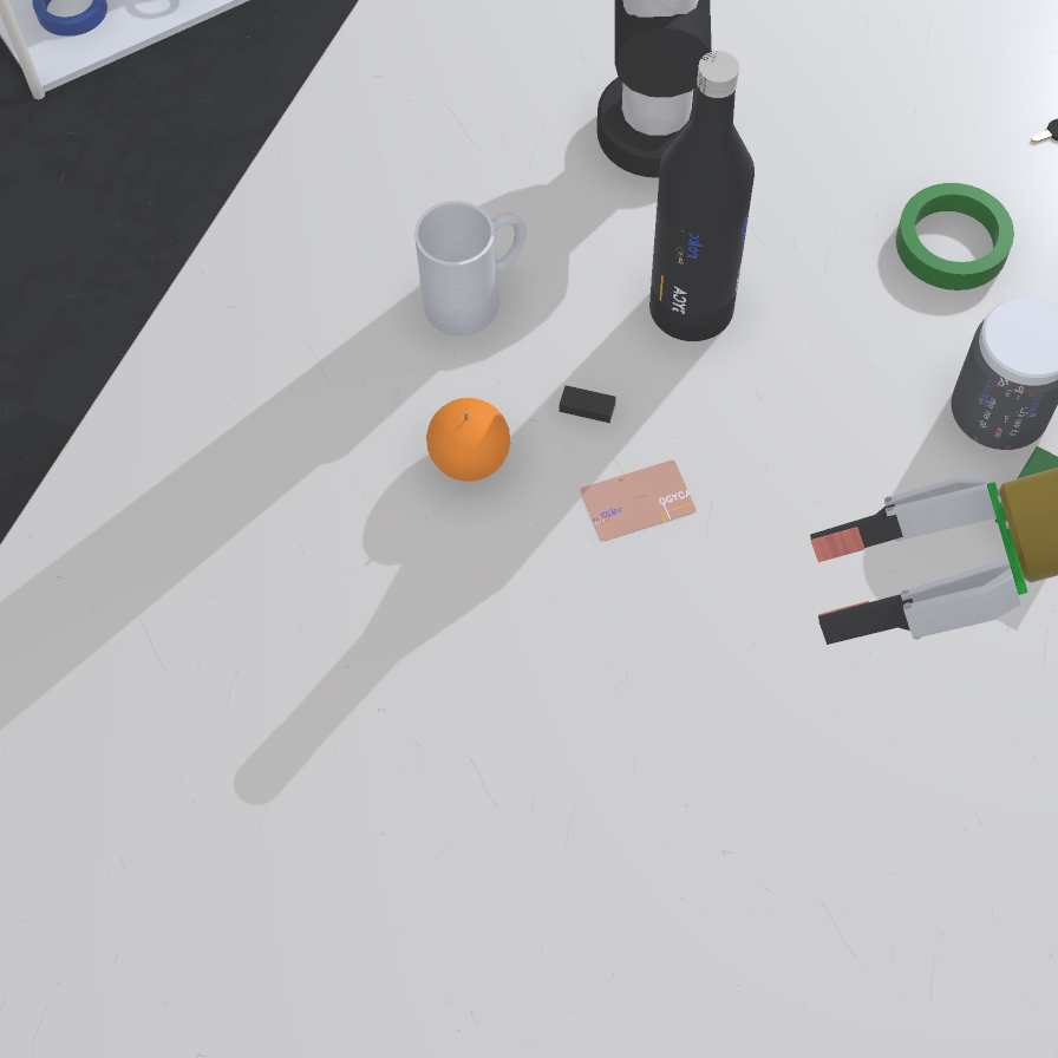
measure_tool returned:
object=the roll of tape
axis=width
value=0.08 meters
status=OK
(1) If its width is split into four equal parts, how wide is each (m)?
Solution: 0.02 meters
